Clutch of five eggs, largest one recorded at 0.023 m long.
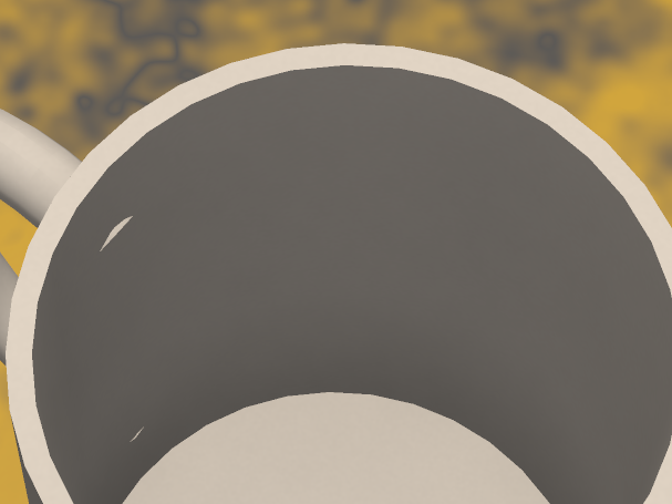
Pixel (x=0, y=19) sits 0.461 m from the camera.
